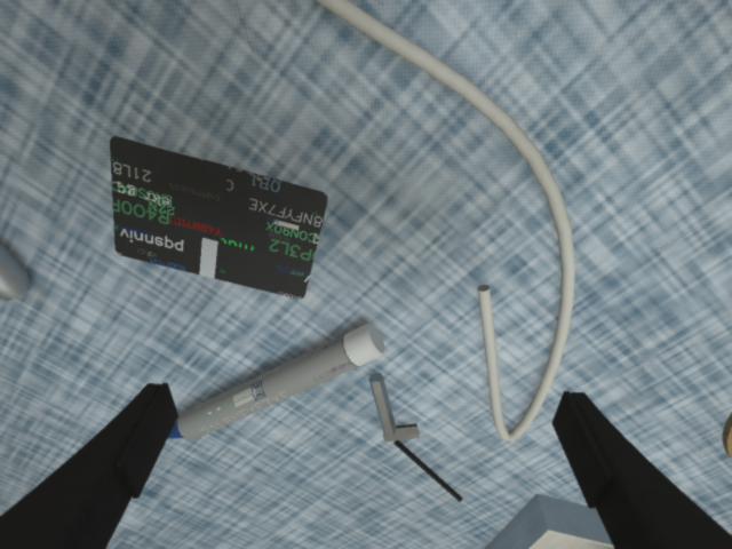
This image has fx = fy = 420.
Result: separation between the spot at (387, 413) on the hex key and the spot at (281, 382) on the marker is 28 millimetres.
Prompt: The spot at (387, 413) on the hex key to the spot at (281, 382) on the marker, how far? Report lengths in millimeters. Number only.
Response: 28

